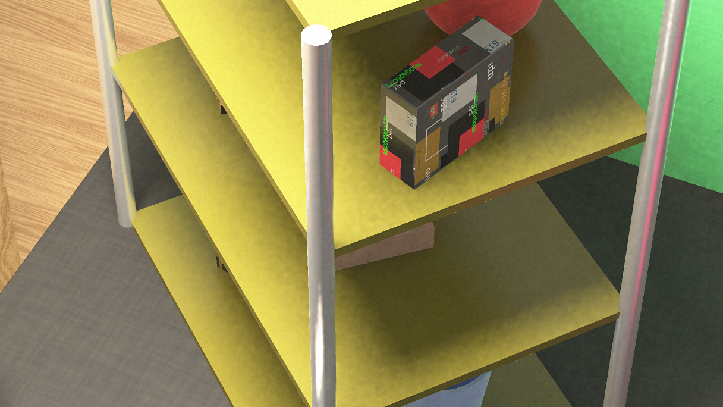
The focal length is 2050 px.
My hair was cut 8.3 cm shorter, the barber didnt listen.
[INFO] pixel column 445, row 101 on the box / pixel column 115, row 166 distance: 50 cm
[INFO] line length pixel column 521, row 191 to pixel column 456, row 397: 15 cm
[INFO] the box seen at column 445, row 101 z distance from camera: 121 cm
